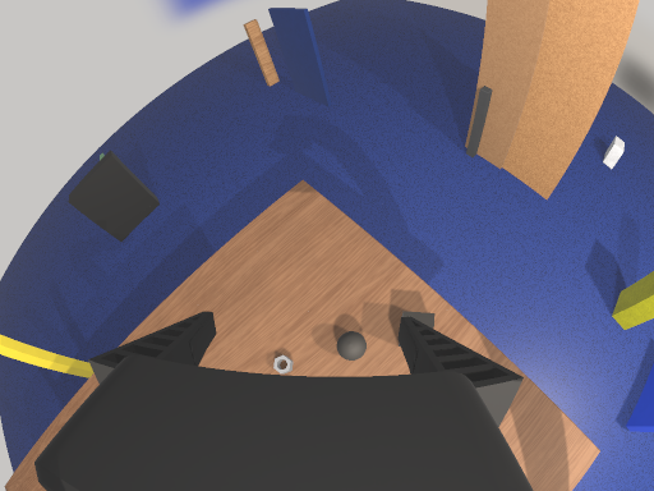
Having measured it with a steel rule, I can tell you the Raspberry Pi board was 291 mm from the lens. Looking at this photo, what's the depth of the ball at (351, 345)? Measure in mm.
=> 364
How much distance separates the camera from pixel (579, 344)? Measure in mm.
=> 1004
